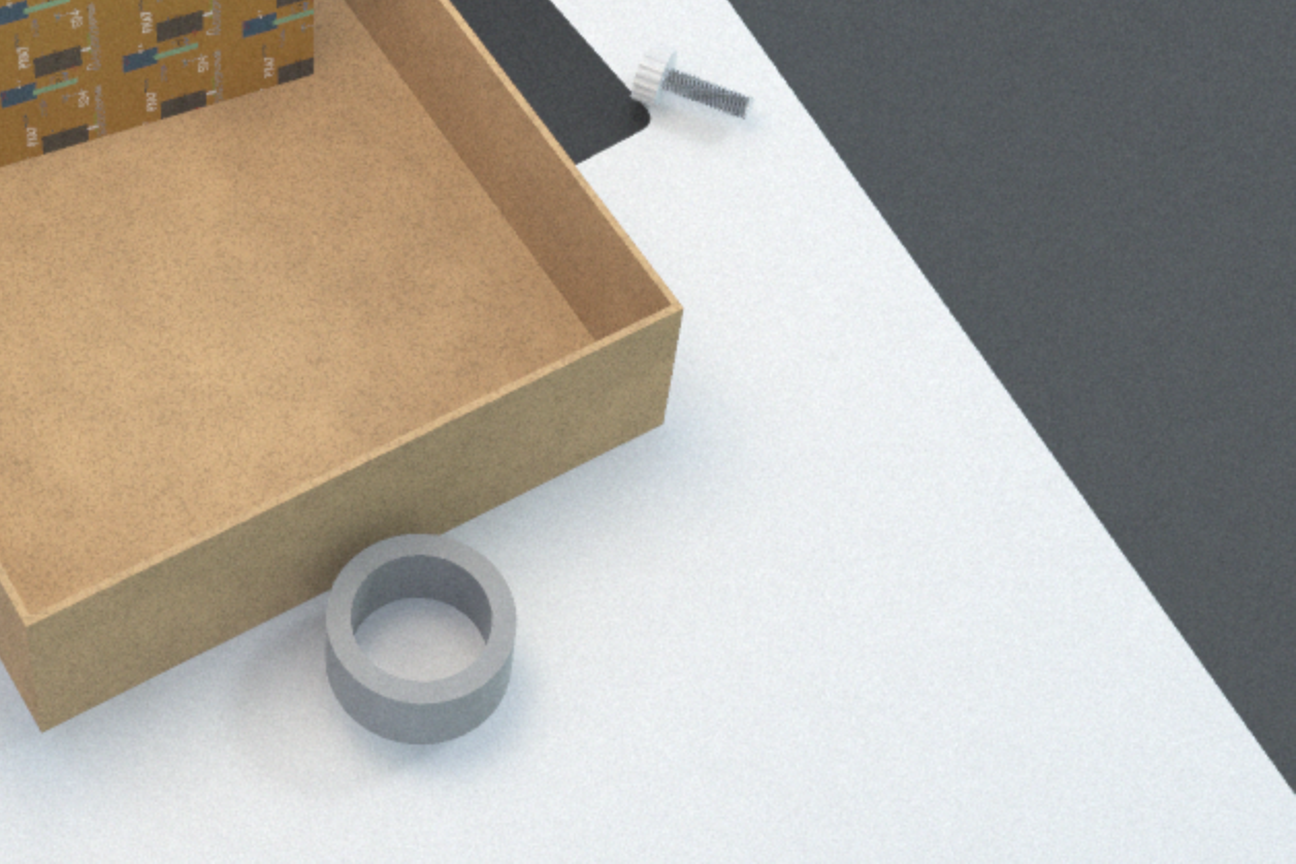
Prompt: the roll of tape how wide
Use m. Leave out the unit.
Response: 0.1

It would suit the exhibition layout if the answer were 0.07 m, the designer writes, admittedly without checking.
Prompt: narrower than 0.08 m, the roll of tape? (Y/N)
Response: N.

